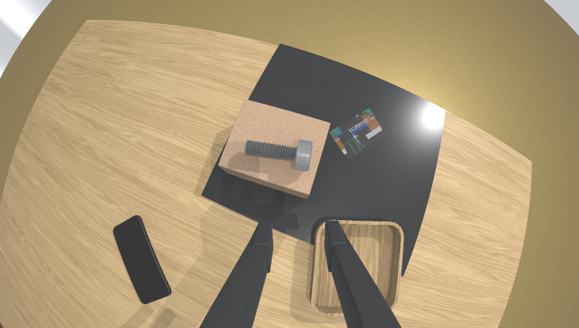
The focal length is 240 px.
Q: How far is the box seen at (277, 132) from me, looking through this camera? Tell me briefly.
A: The box seen at (277, 132) is at a depth of 12.8 inches.
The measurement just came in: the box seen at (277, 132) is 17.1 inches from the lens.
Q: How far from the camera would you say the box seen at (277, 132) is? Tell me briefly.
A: The depth of the box seen at (277, 132) is 17.1 inches.
